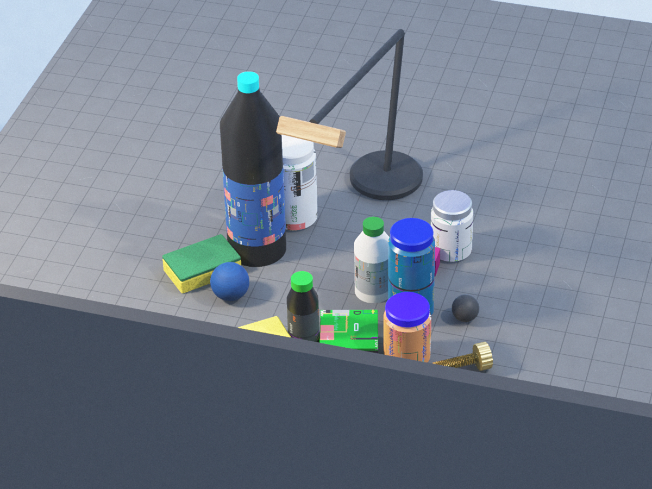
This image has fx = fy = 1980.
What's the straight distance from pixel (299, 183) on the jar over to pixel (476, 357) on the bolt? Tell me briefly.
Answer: approx 0.4 meters
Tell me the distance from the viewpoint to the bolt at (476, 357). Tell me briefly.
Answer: Close to 2.74 meters.
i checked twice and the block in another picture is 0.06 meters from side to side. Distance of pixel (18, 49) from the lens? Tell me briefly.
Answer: 4.7 meters.
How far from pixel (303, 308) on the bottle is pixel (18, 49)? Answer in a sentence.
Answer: The distance is about 2.16 meters.
